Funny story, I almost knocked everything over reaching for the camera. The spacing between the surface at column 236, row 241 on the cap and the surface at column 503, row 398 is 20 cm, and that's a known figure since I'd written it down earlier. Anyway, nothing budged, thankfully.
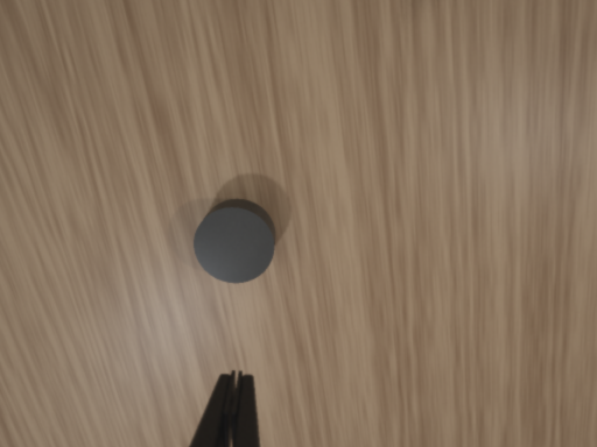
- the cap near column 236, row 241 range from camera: 20 cm.
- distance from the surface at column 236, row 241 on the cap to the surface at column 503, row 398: 20 cm.
